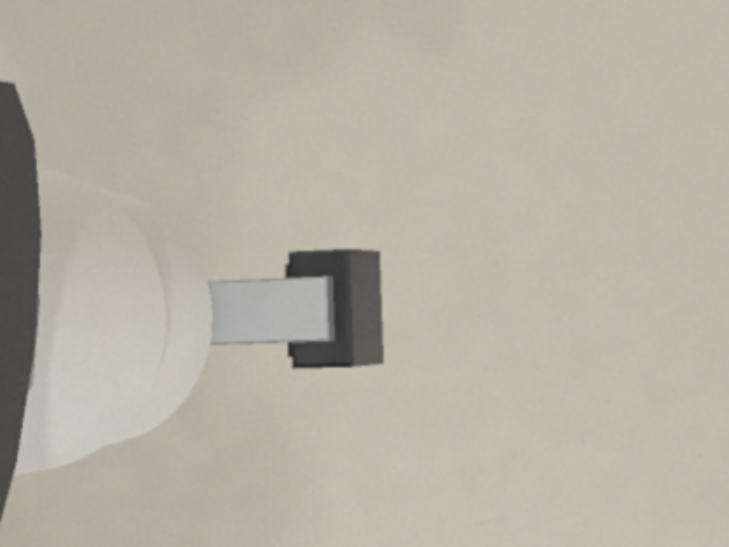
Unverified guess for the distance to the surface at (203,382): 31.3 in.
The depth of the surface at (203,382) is 70.1 in.
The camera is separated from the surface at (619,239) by 73.2 in.
